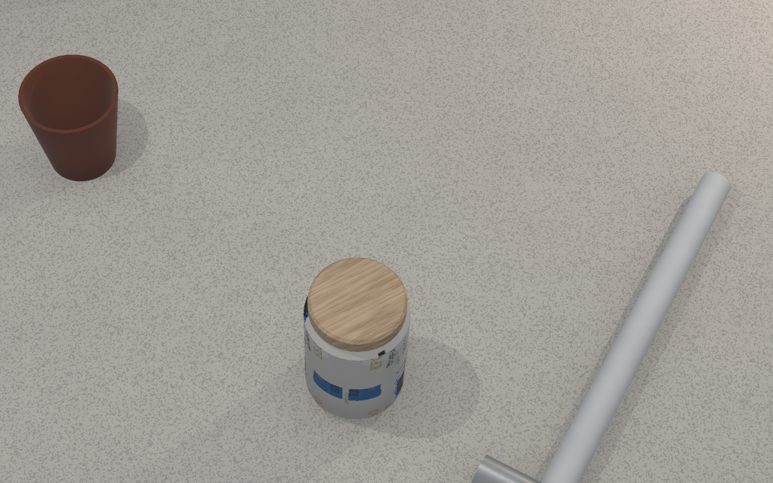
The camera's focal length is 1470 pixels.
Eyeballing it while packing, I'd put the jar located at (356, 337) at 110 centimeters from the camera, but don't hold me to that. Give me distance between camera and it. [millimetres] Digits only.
992
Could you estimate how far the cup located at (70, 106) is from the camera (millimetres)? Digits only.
1197
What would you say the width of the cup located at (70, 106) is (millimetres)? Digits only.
72
